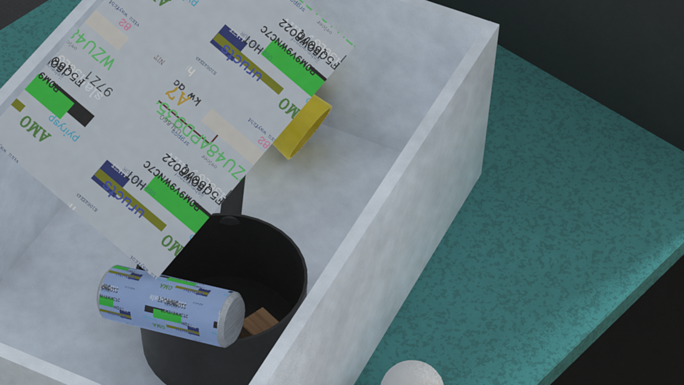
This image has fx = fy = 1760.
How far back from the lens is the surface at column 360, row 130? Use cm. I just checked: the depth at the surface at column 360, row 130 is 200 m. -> 200 m can't be right. It looks like about 200 centimetres.
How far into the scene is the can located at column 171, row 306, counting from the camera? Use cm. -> 163 centimetres.
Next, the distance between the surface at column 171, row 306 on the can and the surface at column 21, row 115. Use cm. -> Looks like 23 centimetres.
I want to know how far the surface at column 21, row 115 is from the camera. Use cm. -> 165 centimetres or so.
